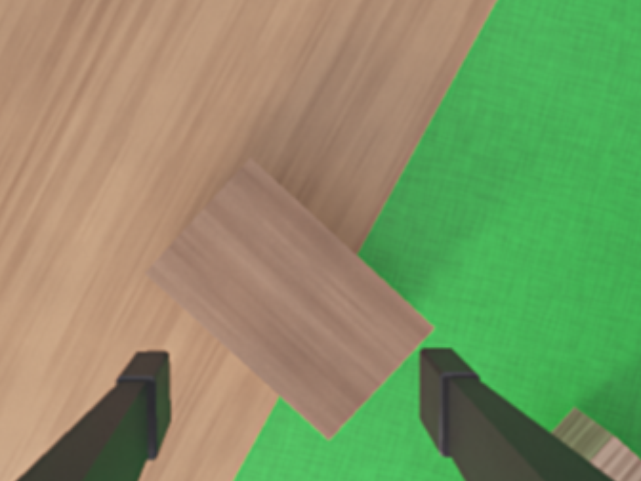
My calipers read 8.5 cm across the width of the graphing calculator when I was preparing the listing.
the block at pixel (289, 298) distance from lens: 24.7 cm
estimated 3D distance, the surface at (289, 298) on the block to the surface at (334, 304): 1.9 cm
